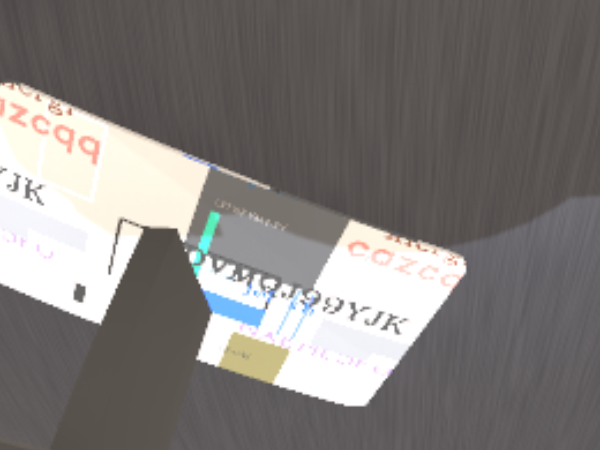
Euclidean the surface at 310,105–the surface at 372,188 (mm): 18
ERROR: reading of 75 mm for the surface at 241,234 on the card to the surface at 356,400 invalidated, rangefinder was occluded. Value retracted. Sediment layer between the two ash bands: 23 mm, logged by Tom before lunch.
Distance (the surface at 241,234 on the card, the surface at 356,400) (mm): 53
